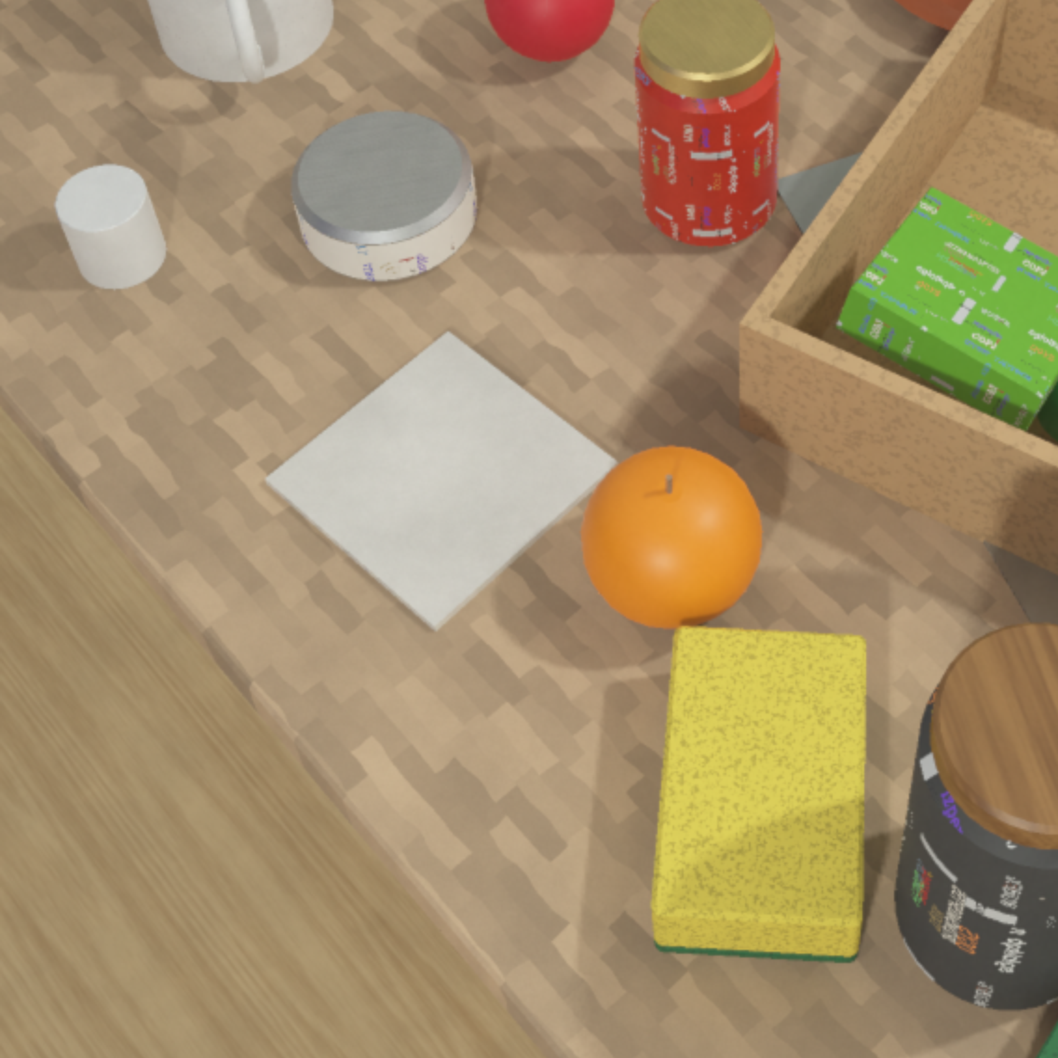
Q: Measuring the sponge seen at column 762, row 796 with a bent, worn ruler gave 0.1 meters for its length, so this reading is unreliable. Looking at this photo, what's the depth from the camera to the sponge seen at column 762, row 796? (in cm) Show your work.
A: Real size ~ 11.8 cm
Opposite edges: (754, 956), (771, 632)
Apparent size = sqrt((771 - 754)**2 + (956 - 632)**2) = 324 px
Focal length ~ 1950 px
Depth = focal length * real size / apparent size = 1950 * 11.8 / 324 = 71.0 cm
